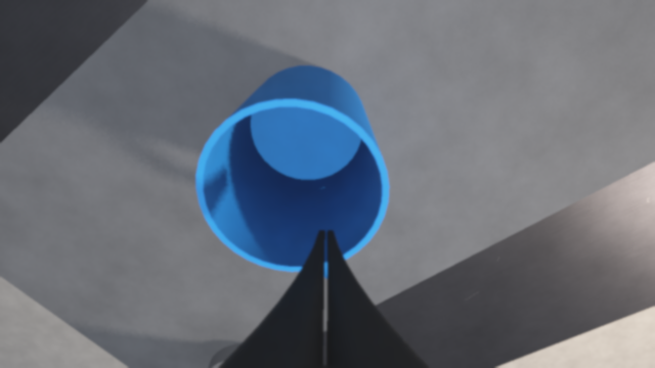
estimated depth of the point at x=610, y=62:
23.4 centimeters
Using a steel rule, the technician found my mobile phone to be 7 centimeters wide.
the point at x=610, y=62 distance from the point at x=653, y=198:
12.4 centimeters
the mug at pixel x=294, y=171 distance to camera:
26.5 centimeters
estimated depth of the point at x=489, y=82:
24 centimeters
